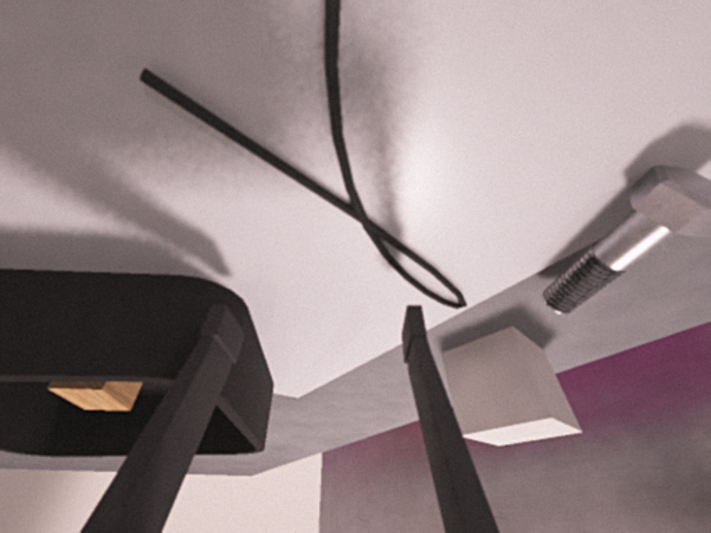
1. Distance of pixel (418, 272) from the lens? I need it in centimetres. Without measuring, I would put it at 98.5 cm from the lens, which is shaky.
15.2
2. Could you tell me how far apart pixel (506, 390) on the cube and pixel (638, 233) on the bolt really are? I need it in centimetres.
11.8
